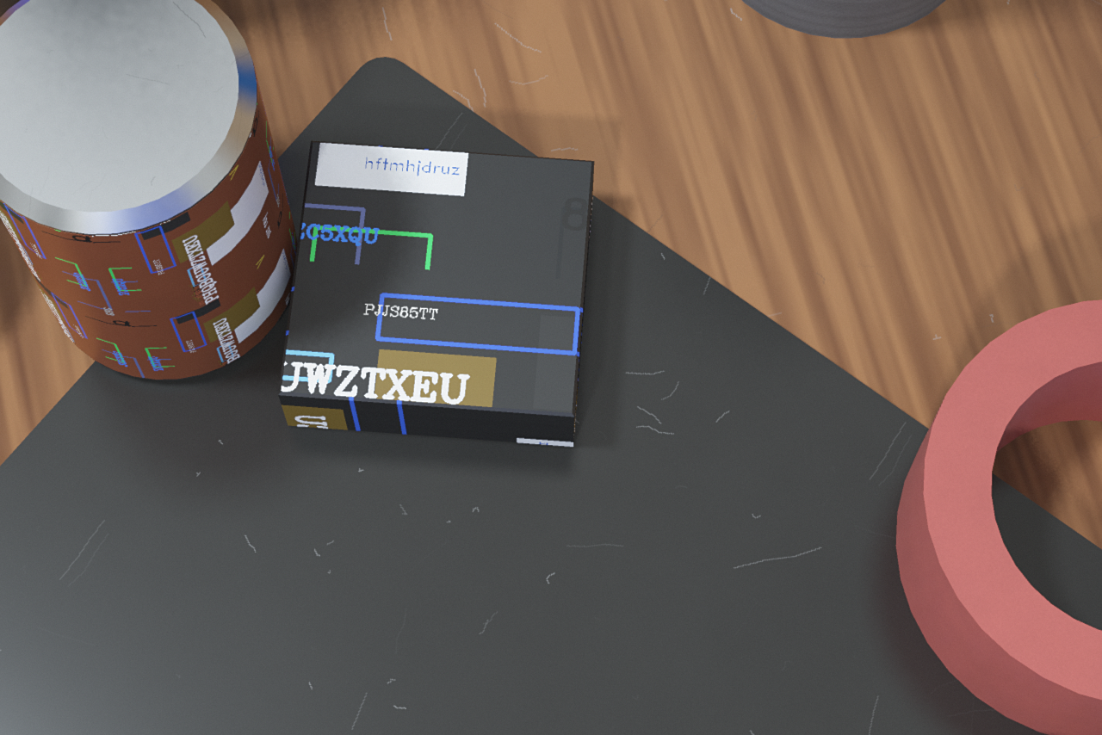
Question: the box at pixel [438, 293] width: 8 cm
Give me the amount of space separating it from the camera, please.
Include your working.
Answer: Real span = 8.0 cm (from the question)
Endpoints: (292, 282), (583, 303)
Span in the image = √((583 − 292)² + (303 − 282)²) = 292 px
Focal length ≈ 2230 px
Distance = focal length × real span / span in the image = 2230 × 8.0 / 292 = 61.1 cm
